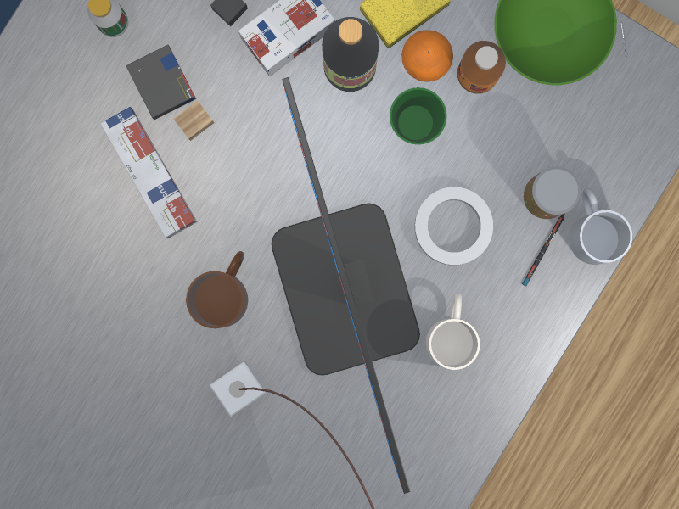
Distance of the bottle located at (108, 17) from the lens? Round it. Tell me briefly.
Approximately 229 cm.
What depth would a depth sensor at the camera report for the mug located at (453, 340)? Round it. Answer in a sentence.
That's 238 cm.
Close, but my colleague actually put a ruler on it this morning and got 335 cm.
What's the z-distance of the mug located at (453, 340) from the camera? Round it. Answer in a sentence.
That's 335 cm.
